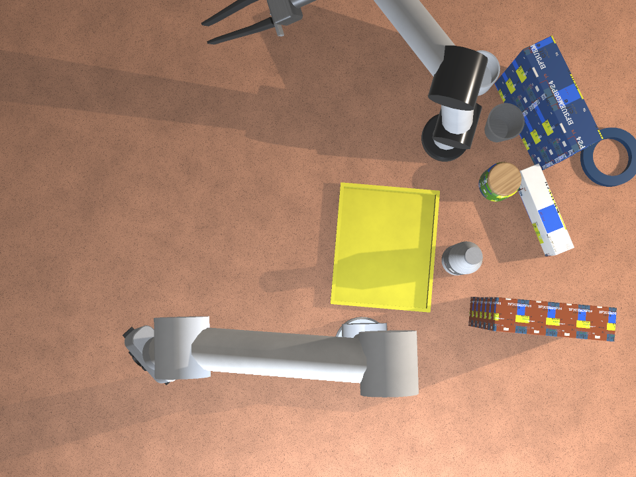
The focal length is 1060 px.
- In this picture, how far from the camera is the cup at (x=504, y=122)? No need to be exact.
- 2.1 meters
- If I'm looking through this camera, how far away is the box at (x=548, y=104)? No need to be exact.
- 1.8 meters
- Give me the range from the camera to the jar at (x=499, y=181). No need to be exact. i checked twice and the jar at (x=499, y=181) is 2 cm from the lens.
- I think there's been a mix-up: it looks like 2 meters, not 2 cm.
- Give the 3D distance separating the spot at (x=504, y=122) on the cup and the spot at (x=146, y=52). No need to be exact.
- 0.7 meters
